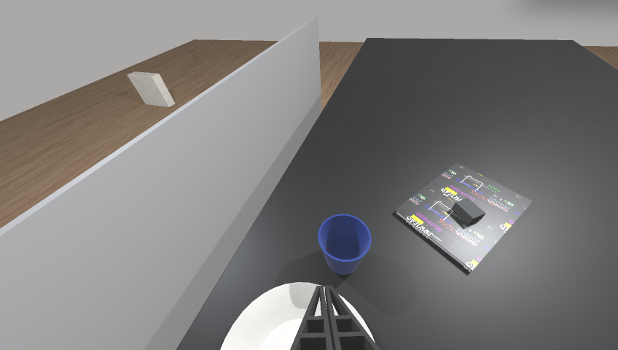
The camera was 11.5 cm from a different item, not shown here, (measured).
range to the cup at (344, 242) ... 41.9 cm
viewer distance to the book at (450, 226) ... 42.7 cm
